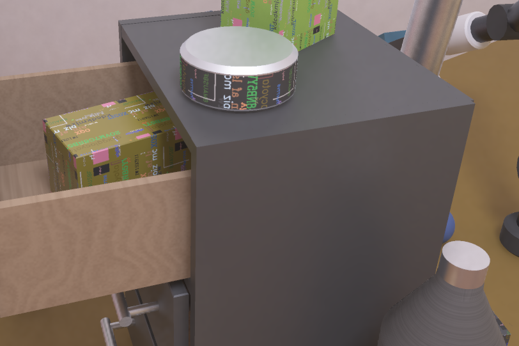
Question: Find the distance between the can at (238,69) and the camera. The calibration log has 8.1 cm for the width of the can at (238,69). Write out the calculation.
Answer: Real span = 8.1 cm (your figure)
Edge pixels: (179, 69), (296, 69)
Span in the image = 296 - 179 = 117 px
Focal length ≈ 660 px
Distance from the camera = focal length * real span / span in the image = 660 * 8.1 / 117 = 45.7 cm
